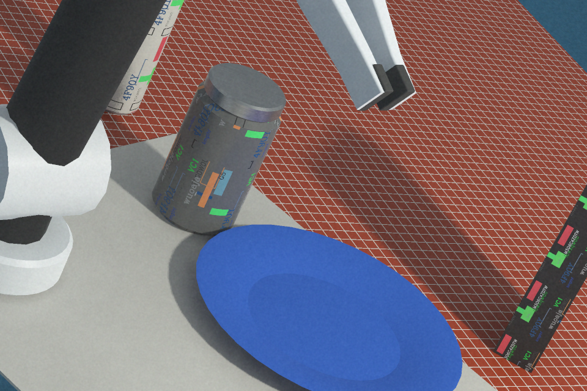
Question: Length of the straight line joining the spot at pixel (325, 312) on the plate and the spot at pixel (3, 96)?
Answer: 0.36 metres

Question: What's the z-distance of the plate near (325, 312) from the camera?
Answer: 1.74 metres

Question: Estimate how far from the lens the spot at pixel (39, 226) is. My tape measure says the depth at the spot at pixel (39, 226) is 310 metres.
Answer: I think there's been a mix-up: it looks like 1.58 metres, not 310 metres.

